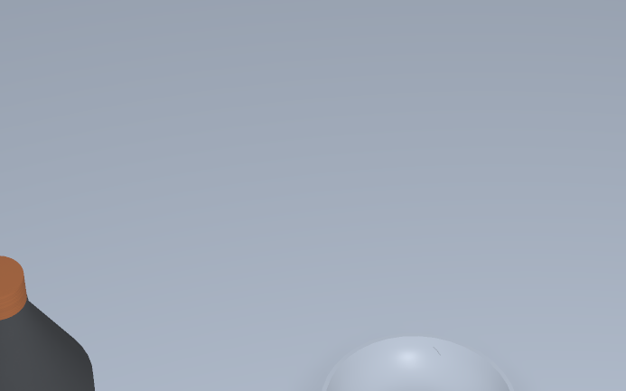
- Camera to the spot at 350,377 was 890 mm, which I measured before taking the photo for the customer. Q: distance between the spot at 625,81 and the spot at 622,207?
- 121 mm
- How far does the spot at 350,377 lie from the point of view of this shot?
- 890 mm
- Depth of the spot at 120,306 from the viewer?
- 943 mm
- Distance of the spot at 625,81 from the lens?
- 1099 mm
